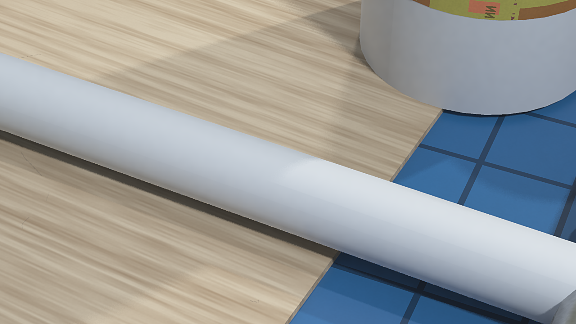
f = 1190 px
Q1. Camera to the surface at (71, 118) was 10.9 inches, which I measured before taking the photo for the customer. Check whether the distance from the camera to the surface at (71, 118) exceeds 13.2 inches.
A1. No.

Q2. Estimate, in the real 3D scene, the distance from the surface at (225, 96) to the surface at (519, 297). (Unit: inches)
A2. 4 inches.

